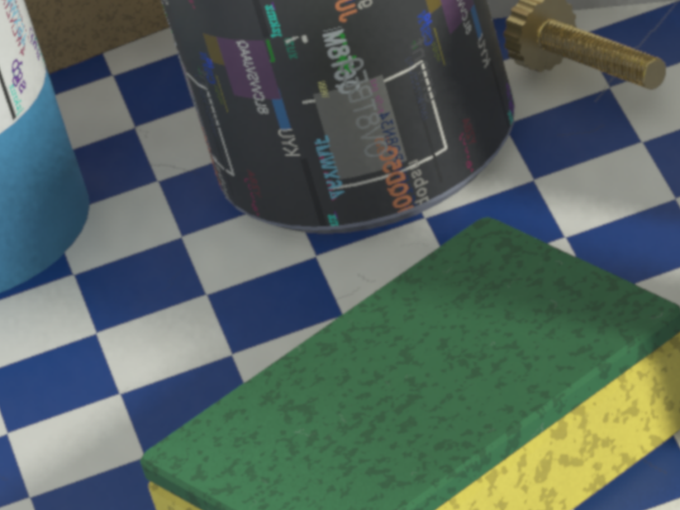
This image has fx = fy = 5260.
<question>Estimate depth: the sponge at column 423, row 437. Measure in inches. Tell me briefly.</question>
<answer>That's 44.1 inches.</answer>
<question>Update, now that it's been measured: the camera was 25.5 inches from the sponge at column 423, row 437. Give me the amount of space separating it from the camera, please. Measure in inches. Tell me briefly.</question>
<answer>That's given as 25.5 inches.</answer>
